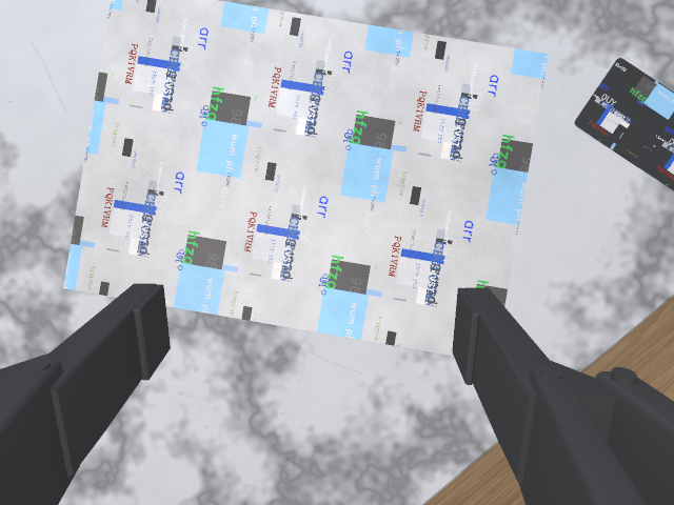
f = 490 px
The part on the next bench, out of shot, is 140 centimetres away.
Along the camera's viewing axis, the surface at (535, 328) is 33.1 centimetres out.
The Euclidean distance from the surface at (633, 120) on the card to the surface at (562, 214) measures 7.7 centimetres.
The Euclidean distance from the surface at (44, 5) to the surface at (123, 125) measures 9.8 centimetres.
